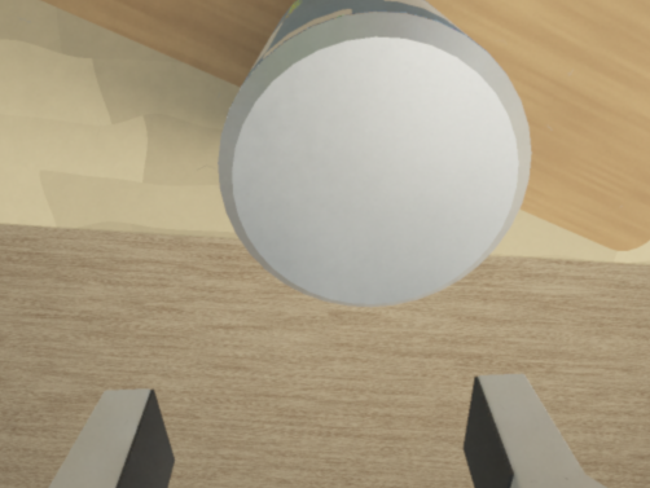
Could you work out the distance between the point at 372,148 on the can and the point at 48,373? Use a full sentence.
The 3D distance between the point at 372,148 on the can and the point at 48,373 comes to 1527 millimetres.
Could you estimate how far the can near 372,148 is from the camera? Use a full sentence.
The z-distance from the camera to the can near 372,148 is 119 millimetres.
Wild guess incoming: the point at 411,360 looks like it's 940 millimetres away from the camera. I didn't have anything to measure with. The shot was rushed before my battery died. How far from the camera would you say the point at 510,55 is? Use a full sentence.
The camera sees the point at 510,55 at a depth of 214 millimetres.
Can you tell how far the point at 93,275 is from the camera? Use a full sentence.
In camera coordinates, the point at 93,275 has a depth of 1231 millimetres.
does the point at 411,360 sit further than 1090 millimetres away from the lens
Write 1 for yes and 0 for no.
1
